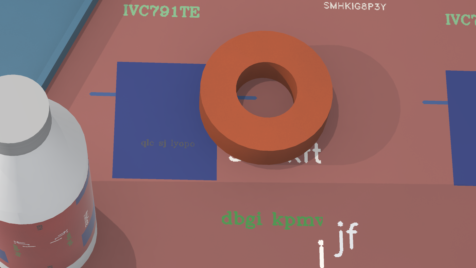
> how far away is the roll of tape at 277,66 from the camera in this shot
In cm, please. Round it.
Roughly 66 centimeters.
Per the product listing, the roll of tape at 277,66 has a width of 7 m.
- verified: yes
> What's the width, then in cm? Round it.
That 7 m doesn't fit this picture. I'd estimate 7 centimeters.
